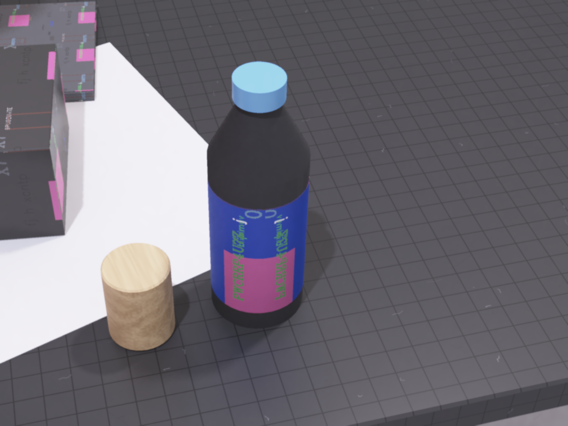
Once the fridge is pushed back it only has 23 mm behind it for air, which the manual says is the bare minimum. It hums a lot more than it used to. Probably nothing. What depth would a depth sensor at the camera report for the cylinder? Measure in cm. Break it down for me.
Actual span: about 6.7 cm
Endpoints: (132, 243), (145, 349)
Apparent span = sqrt((145 - 132)^2 + (349 - 243)^2) = 107 px
Focal length: about 960 px
Distance from the camera = focal length * actual span / apparent span = 960 * 6.7 / 107 = 60.1 cm
